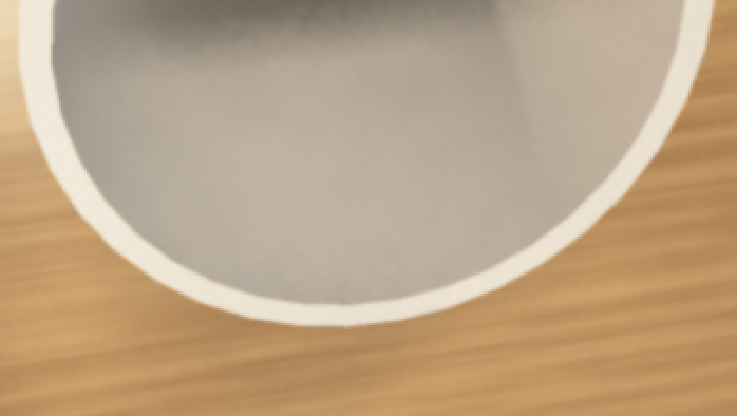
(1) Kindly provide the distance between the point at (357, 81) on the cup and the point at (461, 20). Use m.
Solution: ~0.017 m
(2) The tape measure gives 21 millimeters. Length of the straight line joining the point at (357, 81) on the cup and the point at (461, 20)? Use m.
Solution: 0.021 m, going by the figure you gave.
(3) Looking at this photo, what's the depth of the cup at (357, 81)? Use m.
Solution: 0.211 m.
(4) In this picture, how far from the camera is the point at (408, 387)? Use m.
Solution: The camera is 0.327 m from the point at (408, 387).
